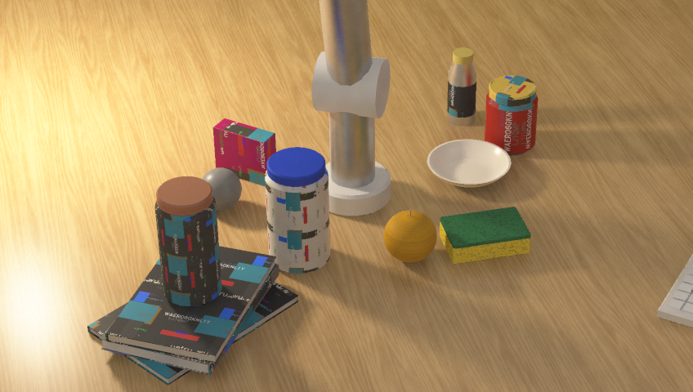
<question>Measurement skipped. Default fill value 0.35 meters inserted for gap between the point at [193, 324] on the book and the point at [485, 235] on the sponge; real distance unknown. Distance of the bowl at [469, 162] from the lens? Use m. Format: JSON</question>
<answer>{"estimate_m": 2.27}</answer>
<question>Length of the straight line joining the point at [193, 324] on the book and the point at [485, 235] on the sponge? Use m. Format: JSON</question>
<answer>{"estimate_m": 0.42}</answer>
